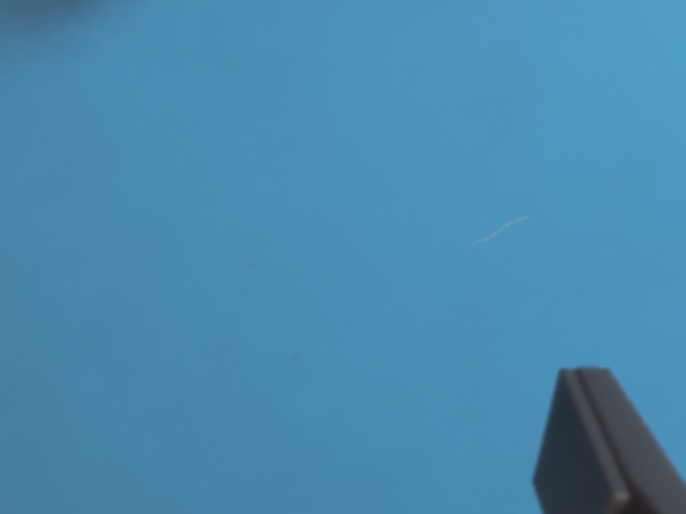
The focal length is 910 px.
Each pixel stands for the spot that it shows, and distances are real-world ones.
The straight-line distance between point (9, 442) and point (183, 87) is 241 millimetres.
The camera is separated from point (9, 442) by 504 millimetres.
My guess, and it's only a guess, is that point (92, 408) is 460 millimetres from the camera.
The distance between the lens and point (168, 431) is 507 millimetres.
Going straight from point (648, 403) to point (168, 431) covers 263 millimetres.
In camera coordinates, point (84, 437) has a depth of 505 millimetres.
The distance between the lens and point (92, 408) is 495 millimetres.
